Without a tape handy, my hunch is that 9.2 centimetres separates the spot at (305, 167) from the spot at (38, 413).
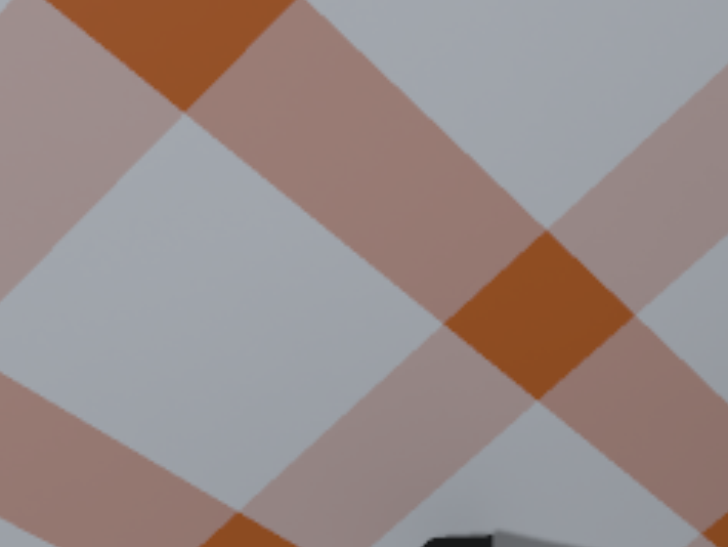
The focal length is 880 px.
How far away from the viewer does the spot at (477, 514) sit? 10.8 centimetres
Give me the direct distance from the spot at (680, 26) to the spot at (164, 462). 7.2 centimetres
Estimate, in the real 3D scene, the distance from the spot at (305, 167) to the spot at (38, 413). 3.8 centimetres
